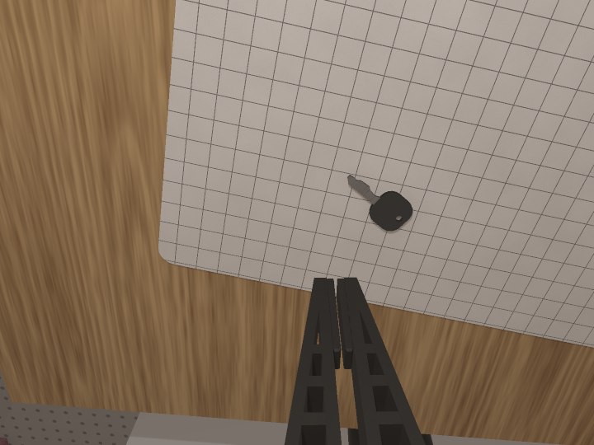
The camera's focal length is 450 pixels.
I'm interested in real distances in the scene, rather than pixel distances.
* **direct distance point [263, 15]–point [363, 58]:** 5.6 cm
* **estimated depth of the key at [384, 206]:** 26.9 cm
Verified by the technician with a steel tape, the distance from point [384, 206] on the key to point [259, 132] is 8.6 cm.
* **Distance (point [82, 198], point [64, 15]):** 10.6 cm
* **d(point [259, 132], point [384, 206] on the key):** 8.6 cm
